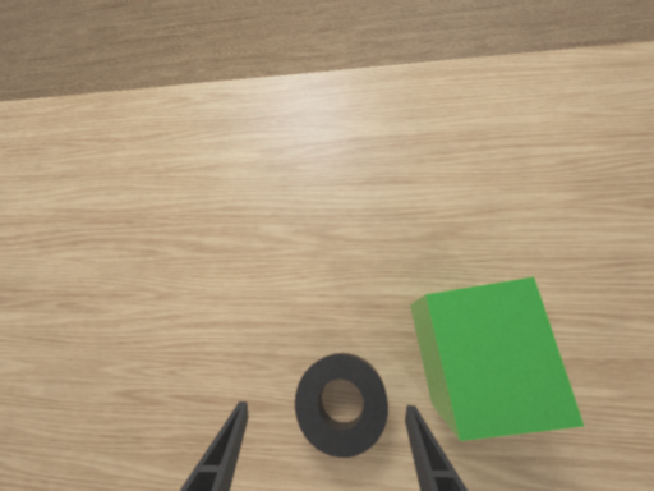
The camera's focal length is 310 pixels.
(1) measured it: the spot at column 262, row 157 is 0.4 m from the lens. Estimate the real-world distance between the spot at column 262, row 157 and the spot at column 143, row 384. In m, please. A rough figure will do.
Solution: about 0.3 m
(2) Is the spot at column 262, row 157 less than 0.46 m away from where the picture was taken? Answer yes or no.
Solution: yes
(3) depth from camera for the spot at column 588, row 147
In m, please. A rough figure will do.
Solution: about 0.34 m
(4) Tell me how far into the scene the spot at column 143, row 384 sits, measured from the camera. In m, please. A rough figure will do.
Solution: about 0.35 m
